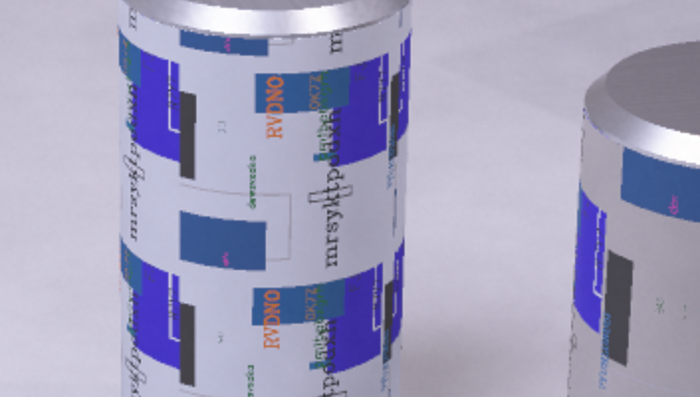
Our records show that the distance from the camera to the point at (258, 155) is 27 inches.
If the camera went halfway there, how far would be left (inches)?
13.5 inches
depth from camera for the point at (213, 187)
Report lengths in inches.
Around 27.2 inches
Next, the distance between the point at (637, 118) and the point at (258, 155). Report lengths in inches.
Around 3.9 inches
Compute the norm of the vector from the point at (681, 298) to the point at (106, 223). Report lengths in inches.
Around 11.1 inches
